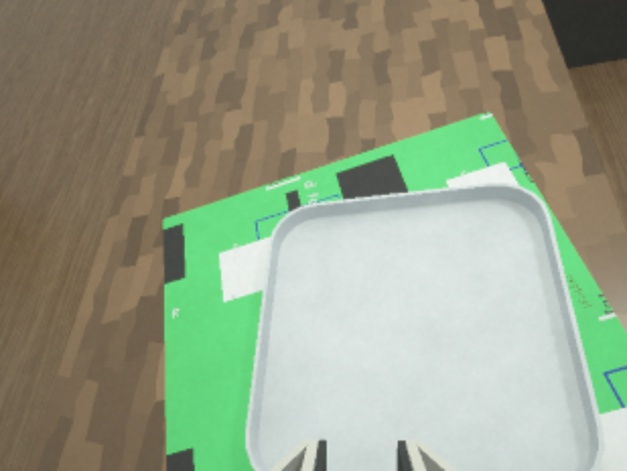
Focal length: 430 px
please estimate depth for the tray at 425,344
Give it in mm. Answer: Approximately 344 millimeters
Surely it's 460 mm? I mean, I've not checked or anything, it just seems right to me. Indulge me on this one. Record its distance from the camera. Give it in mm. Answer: Approximately 344 millimeters
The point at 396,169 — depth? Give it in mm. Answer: Approximately 463 millimeters
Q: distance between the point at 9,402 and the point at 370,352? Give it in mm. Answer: Approximately 1567 millimeters
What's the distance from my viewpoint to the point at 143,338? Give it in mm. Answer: Approximately 429 millimeters
